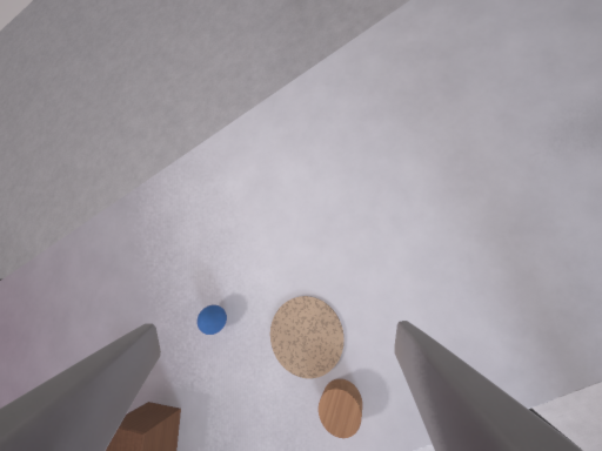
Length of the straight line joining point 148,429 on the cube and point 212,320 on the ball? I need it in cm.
14.6
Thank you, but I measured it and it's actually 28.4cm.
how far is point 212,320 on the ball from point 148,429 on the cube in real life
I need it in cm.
28.4
